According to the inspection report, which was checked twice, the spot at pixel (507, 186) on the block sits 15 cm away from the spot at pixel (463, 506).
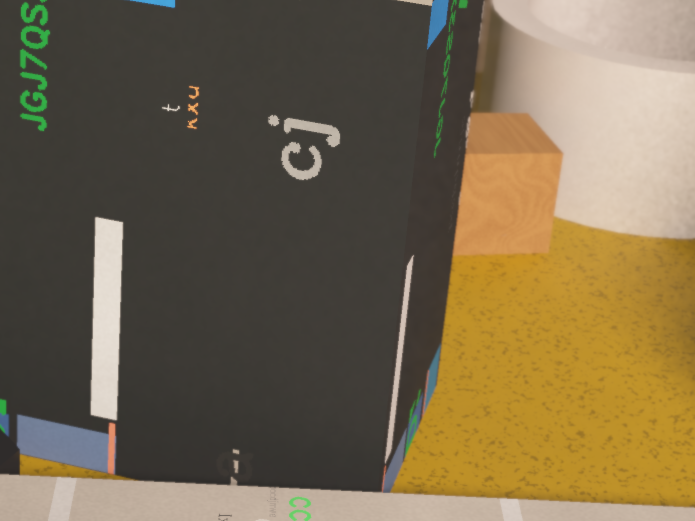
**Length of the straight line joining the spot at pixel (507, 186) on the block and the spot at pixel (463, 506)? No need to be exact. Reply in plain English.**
15 cm

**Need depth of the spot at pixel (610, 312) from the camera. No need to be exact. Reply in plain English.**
43 cm.

